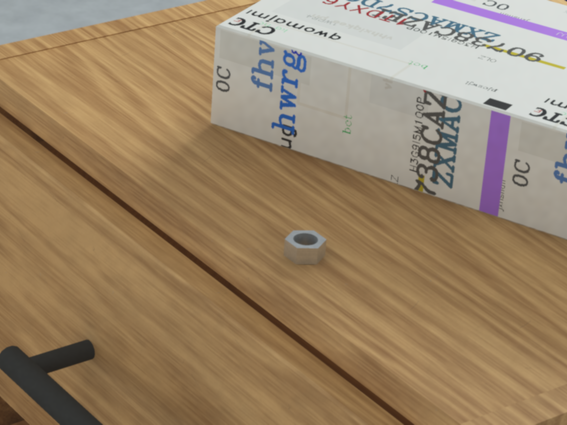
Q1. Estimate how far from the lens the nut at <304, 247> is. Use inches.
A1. 29.5 inches.

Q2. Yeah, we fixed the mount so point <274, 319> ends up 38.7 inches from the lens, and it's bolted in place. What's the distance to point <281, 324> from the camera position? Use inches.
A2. 38.6 inches.

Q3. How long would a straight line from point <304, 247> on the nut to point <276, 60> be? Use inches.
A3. 3.9 inches.

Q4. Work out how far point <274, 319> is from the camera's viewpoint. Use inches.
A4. 38.7 inches.

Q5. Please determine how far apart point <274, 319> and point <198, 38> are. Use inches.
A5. 5.6 inches.

